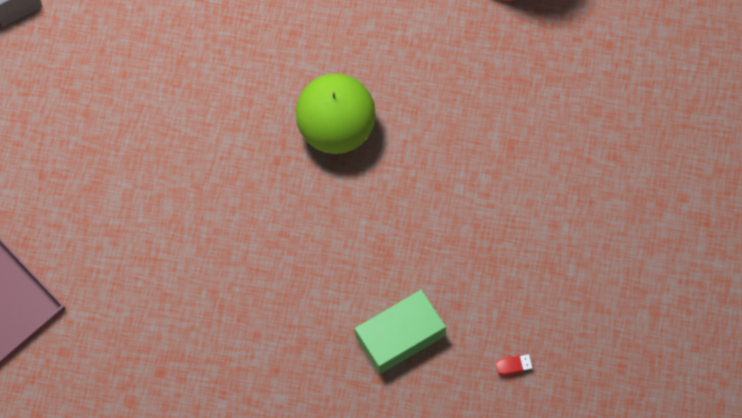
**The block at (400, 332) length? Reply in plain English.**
The overall length of the block at (400, 332) works out to 8 cm.

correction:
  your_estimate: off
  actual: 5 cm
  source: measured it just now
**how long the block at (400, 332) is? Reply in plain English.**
The true length of the block at (400, 332), not its pixel size, is 5 cm.

